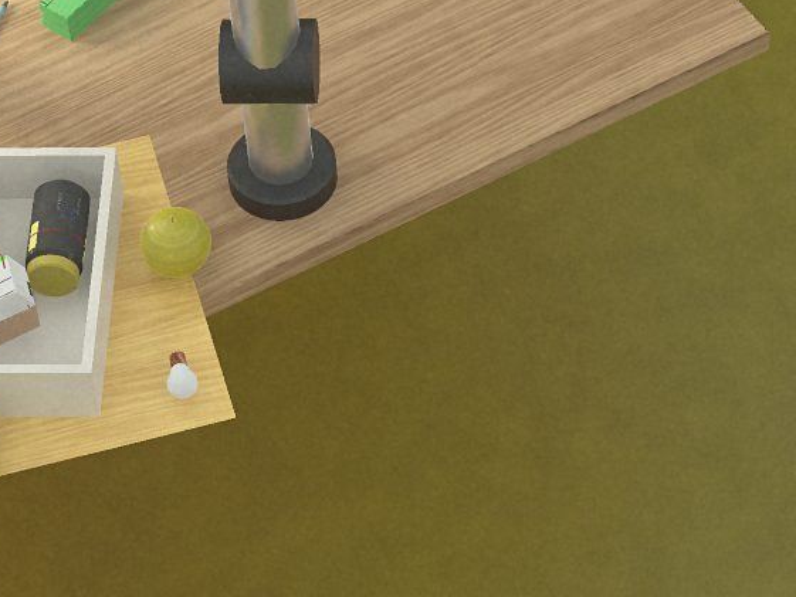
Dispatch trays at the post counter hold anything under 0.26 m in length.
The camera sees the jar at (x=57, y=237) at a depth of 3.4 m.
